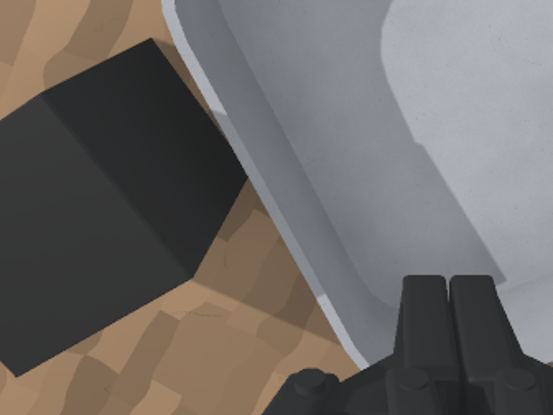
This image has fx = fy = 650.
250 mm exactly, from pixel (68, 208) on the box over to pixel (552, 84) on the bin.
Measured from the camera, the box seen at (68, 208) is 279 mm away.
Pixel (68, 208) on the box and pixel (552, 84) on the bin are 250 mm apart.
